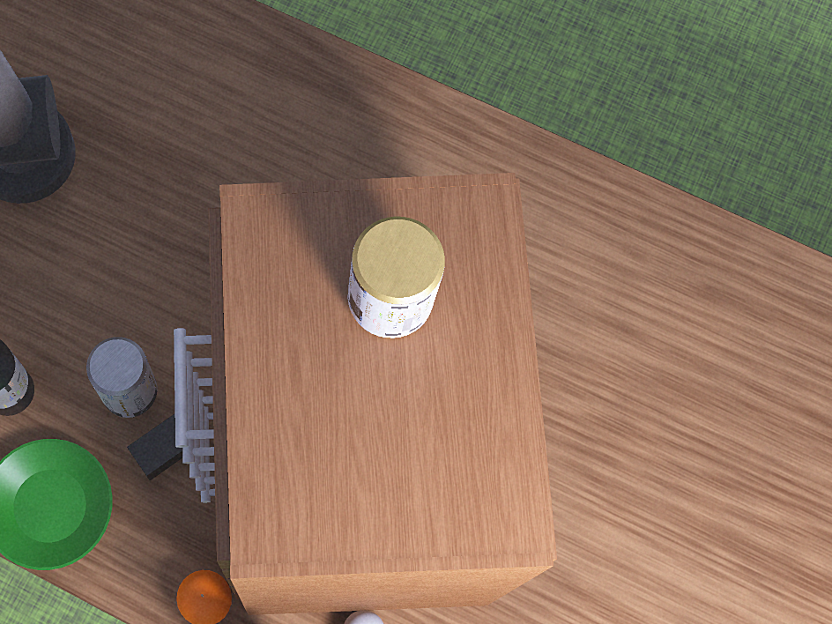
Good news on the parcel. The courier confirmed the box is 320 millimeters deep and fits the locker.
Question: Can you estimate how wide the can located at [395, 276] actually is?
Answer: Around 70 millimeters.

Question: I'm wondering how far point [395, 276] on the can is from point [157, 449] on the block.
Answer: Around 551 millimeters.

